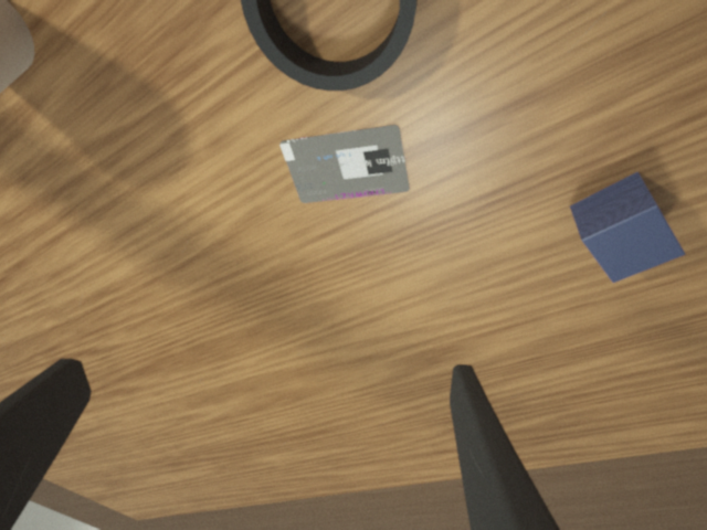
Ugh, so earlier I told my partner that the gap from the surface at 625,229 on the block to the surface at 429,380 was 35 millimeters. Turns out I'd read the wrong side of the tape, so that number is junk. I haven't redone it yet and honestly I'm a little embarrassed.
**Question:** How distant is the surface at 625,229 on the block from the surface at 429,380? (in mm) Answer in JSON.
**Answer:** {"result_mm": 279}

